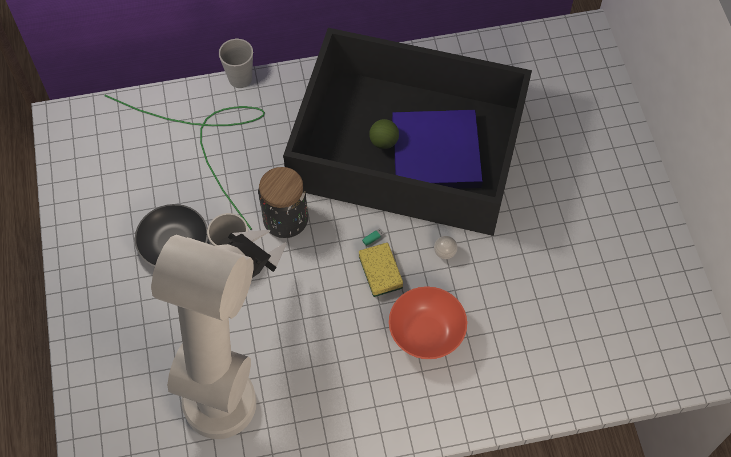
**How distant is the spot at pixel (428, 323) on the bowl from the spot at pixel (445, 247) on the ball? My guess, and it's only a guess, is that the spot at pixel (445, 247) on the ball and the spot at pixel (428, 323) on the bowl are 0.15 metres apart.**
Approx. 0.14 metres.

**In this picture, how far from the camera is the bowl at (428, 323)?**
Approx. 1.96 metres.

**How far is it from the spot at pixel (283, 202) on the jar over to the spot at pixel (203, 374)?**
Approx. 0.38 metres.

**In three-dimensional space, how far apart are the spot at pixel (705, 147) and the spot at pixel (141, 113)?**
Approx. 1.07 metres.

